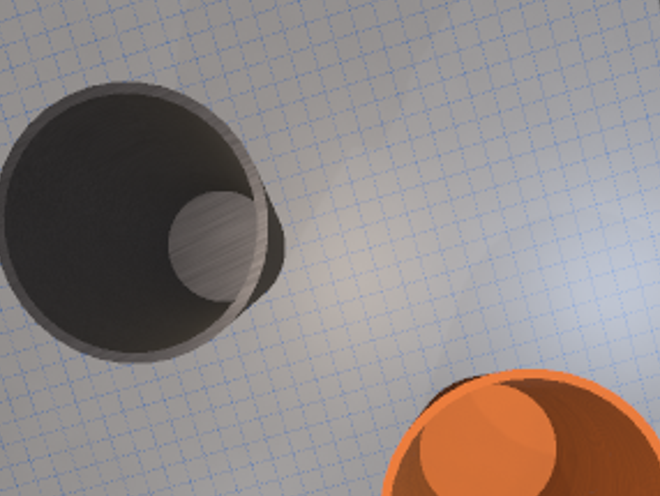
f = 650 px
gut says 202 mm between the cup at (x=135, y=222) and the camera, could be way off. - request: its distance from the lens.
About 254 mm.

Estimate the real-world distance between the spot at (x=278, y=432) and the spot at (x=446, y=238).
About 111 mm.

